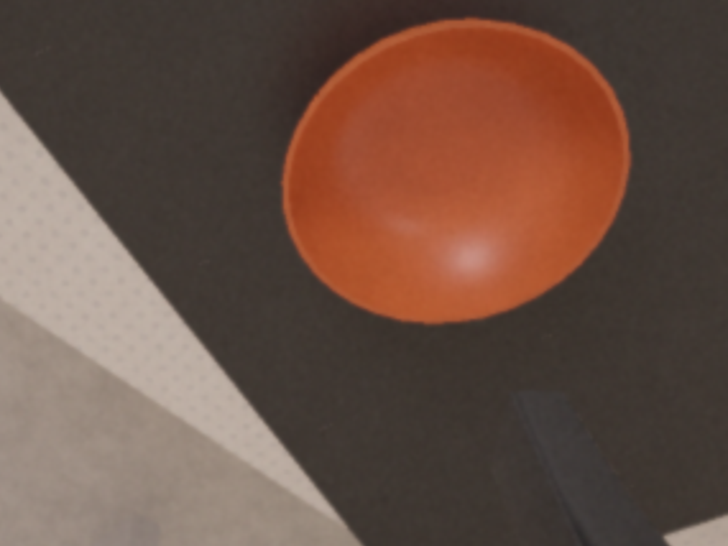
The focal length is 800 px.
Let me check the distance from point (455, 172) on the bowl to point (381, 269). Approximately 7.3 cm.
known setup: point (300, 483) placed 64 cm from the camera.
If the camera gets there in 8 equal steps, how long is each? 8 cm.
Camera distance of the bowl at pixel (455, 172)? Approximately 49.3 cm.
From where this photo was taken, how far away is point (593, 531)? Approximately 11.3 cm.
